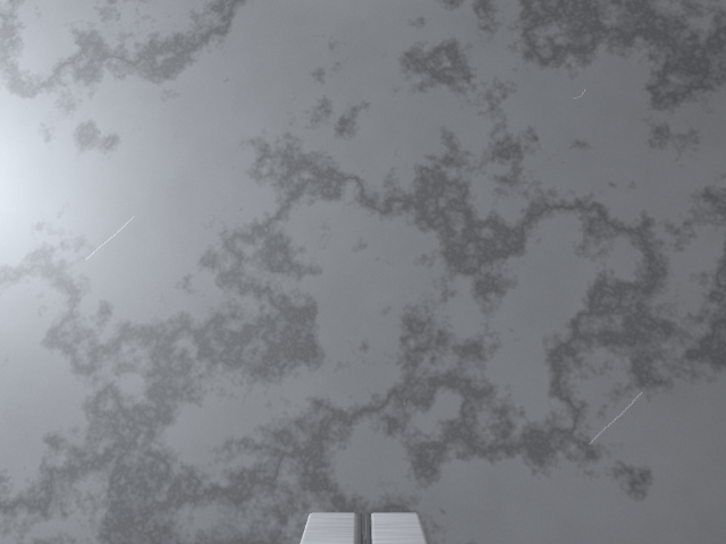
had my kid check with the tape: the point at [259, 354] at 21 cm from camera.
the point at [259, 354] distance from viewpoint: 21 cm
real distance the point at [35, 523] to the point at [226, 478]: 7.4 cm
